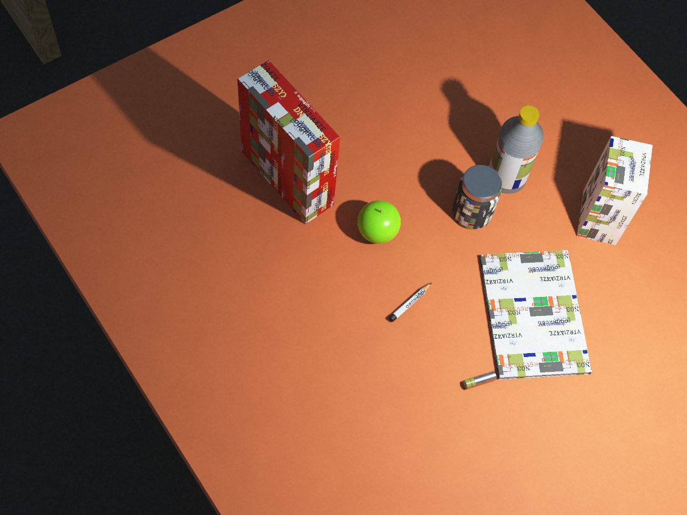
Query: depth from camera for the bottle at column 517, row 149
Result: Estimated at 1.7 m.
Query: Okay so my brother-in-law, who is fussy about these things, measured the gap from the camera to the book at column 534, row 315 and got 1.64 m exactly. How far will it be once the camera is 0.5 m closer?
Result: It works out to 1.14 m.
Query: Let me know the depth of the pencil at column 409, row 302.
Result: That's 1.64 m.
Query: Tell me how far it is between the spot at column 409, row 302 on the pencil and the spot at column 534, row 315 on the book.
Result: I get 0.19 m.
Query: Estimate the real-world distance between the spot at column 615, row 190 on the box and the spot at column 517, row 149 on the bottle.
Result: Straight line: 0.16 m.
